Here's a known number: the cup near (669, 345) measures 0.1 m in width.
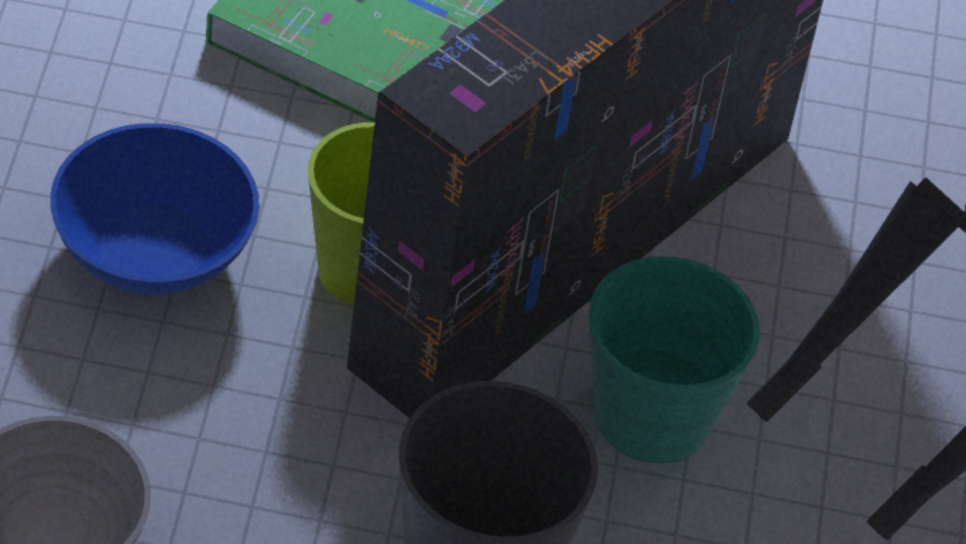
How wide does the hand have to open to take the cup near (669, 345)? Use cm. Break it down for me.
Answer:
Real size ≈ 10.0 cm (your figure)
So the width is 10.0 cm.
